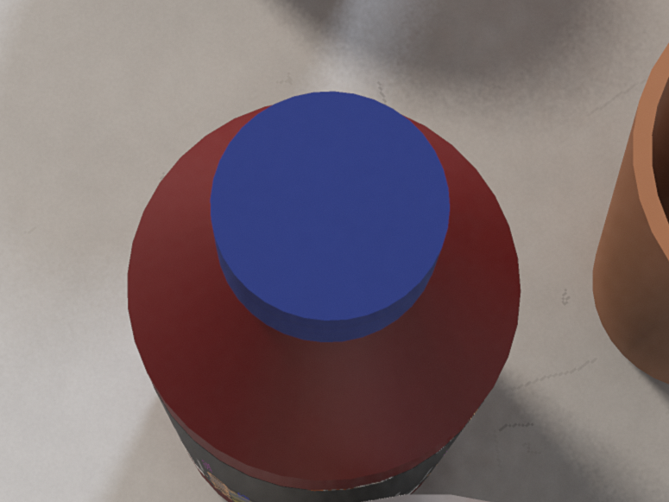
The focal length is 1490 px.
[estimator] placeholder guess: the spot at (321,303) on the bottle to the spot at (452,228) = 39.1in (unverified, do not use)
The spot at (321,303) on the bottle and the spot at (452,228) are 1.3in apart.
